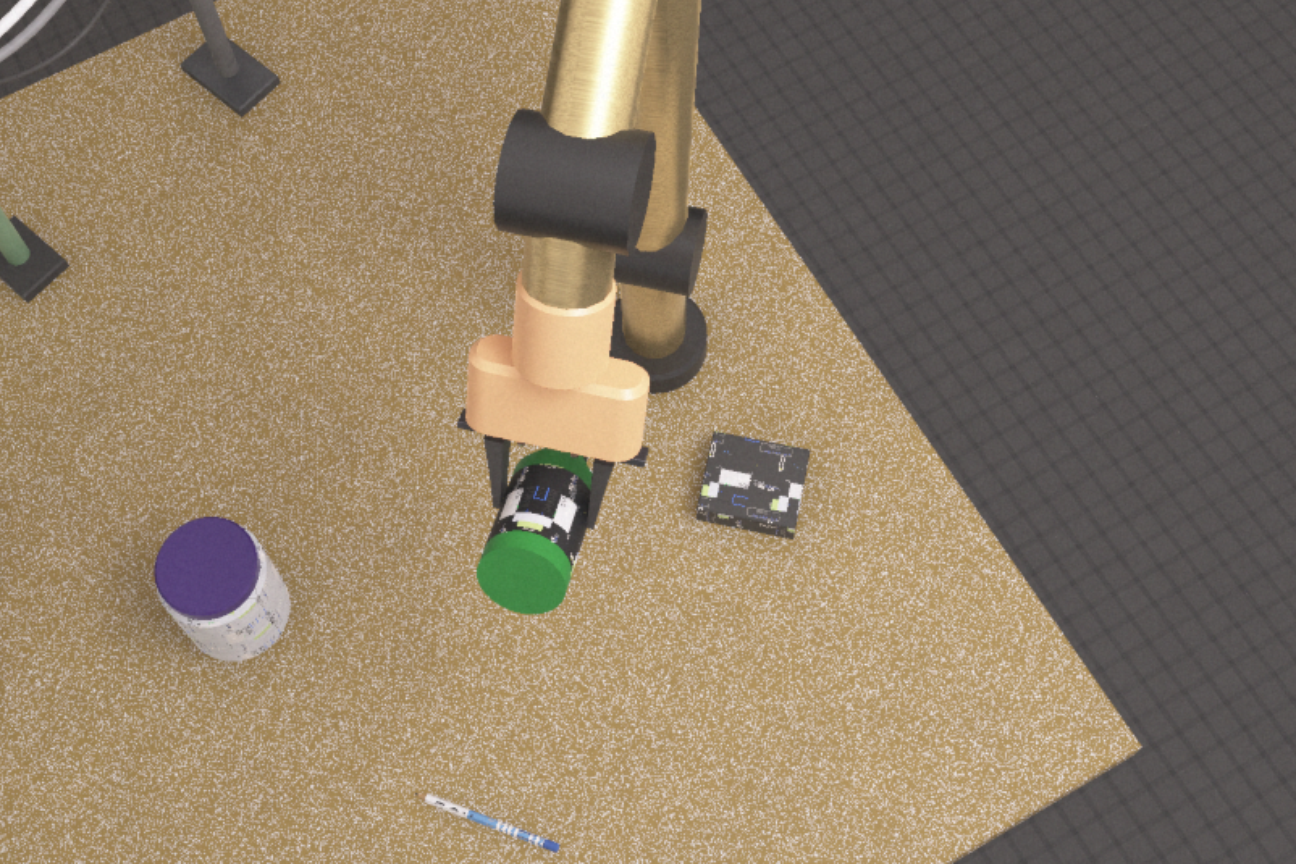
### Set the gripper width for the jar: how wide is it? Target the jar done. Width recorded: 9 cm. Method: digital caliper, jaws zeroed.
9 cm.

